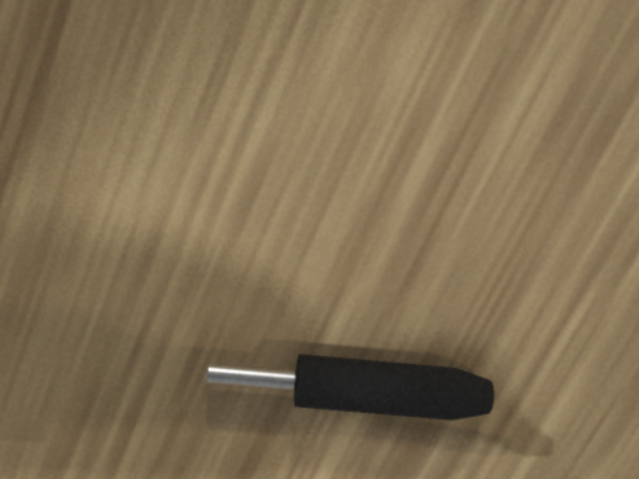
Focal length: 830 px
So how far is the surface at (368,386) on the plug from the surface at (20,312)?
roughly 7 centimeters
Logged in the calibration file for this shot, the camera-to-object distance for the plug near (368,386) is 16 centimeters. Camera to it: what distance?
16 centimeters
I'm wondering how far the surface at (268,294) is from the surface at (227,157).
roughly 2.9 centimeters
